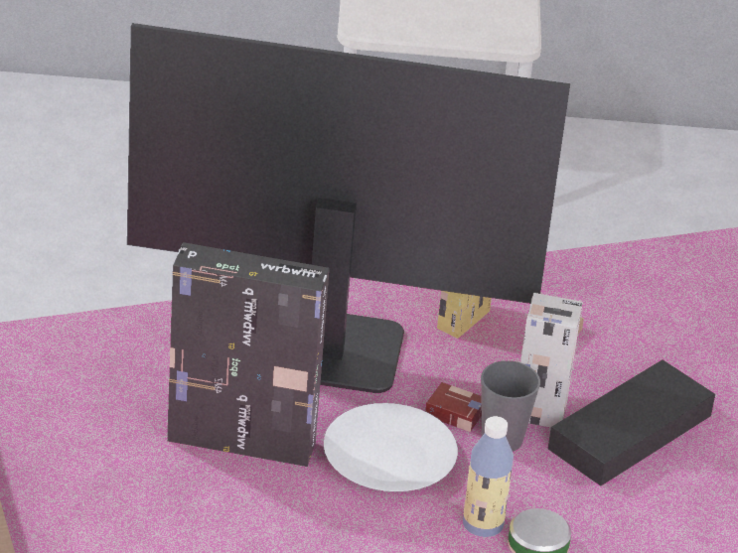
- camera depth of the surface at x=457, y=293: 3.81 metres
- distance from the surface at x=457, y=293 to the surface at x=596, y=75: 2.31 metres
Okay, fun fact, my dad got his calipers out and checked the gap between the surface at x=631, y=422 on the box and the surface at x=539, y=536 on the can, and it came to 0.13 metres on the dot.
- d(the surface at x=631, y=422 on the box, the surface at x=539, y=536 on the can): 0.13 metres
